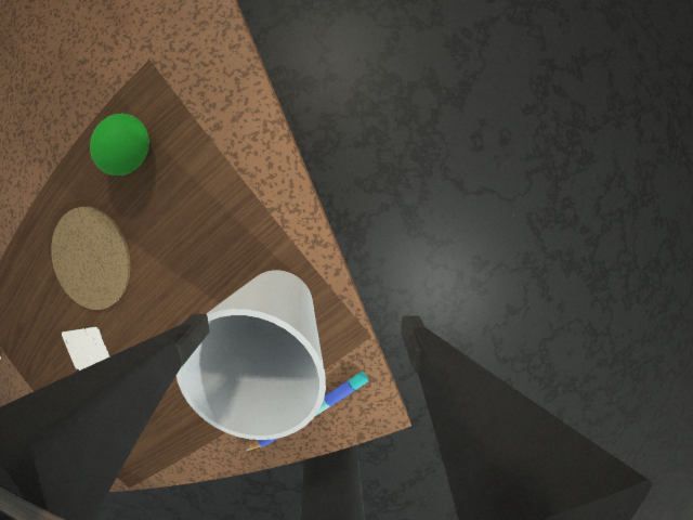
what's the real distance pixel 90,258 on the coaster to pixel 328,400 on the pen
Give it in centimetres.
23.6
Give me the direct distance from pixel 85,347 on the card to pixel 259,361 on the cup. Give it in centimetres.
19.5
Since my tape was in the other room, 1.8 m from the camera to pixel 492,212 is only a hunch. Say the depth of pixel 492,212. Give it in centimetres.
91.4
